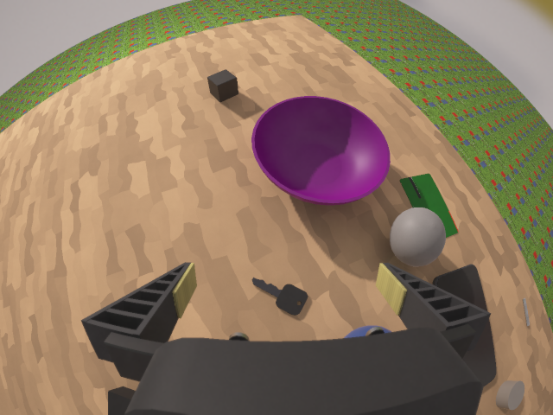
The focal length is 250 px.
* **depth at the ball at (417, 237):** 18.7 cm.
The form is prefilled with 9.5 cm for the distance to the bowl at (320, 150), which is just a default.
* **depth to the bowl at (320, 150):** 28.3 cm.
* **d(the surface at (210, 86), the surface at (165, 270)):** 25.3 cm.
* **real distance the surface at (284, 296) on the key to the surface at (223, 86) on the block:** 27.1 cm.
